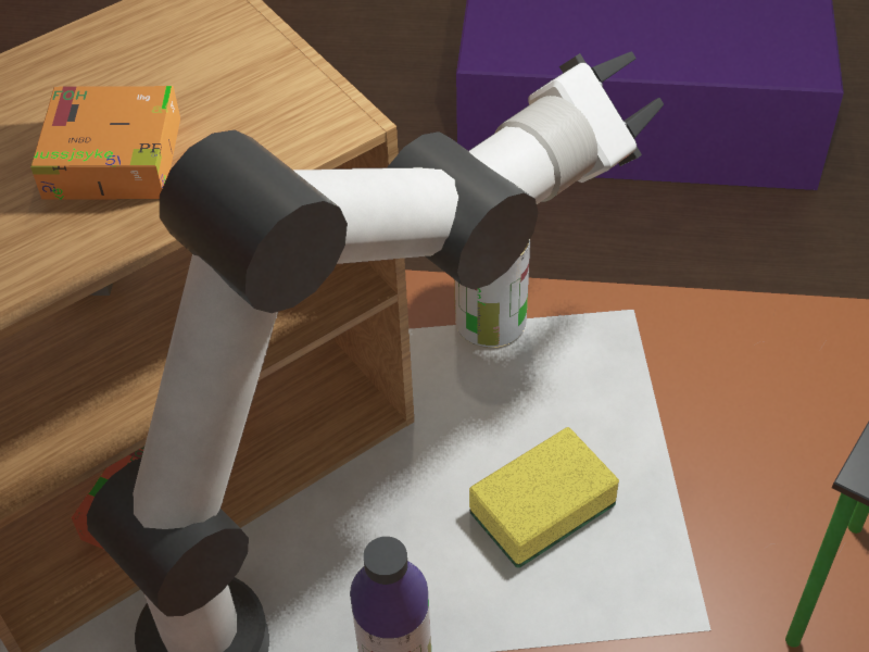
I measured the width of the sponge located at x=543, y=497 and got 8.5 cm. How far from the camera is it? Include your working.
Actual span = 8.5 cm (as stated)
Endpoints: (518, 456), (569, 534)
Apparent span = sqrt((569 - 518)^2 + (534 - 456)^2) = 93 px
Focal length ≈ 1370 px
Depth = focal length * actual span / apparent span = 1370 * 8.5 / 93 = 125.2 cm
